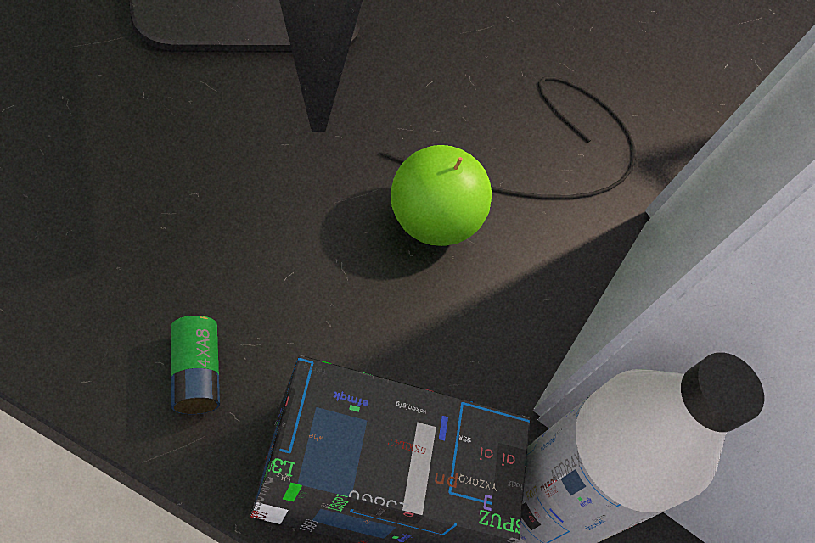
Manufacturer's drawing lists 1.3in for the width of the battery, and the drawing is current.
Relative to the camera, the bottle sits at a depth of 18.8in.
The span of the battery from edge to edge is 1.3in.
